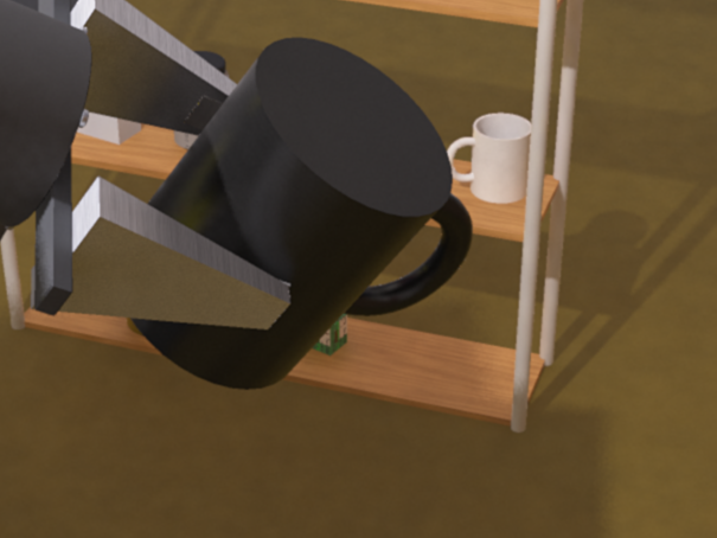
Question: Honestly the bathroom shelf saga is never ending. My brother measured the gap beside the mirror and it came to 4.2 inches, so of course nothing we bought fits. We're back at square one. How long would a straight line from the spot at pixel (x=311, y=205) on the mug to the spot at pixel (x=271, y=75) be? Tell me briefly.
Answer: ~1.6 inches

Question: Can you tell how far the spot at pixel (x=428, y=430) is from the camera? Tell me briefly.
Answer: I'd say 84.4 inches.

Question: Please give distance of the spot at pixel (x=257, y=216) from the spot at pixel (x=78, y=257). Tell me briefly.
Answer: Estimated: 2.1 inches.

